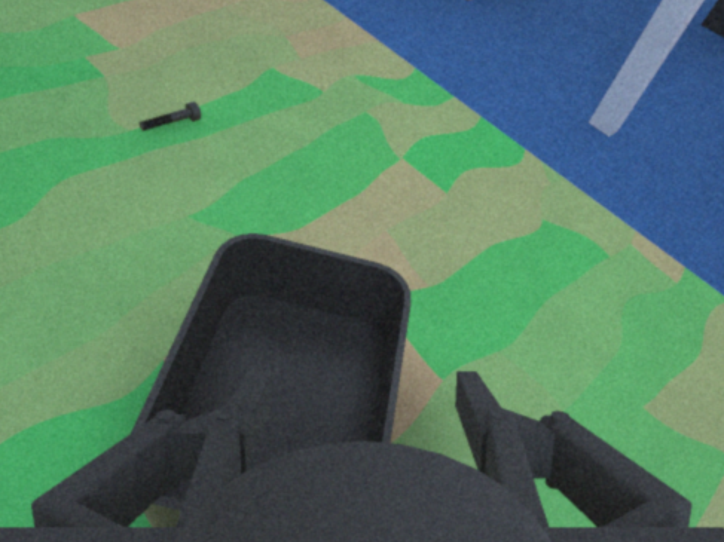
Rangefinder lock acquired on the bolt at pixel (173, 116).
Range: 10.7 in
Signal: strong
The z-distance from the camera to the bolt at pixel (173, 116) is 10.7 in.
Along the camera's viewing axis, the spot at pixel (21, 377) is 7.4 in out.
